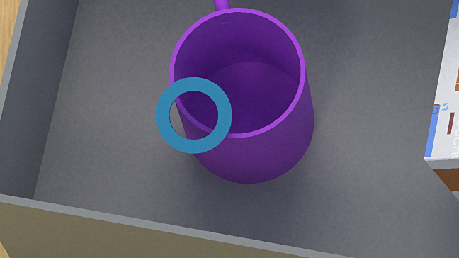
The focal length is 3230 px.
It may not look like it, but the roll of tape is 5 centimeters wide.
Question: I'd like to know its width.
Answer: 5 centimeters

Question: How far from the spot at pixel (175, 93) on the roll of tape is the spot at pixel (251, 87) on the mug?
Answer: 15 centimeters

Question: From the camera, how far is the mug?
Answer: 226 centimeters from the camera.

